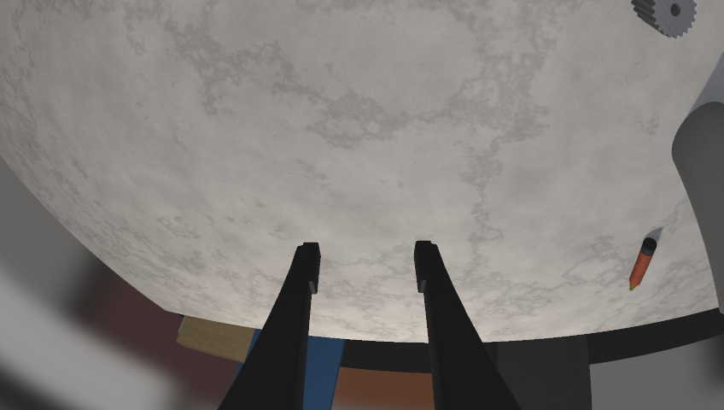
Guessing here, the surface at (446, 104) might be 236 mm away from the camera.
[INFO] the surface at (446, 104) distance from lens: 170 mm
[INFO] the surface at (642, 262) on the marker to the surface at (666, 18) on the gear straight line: 231 mm
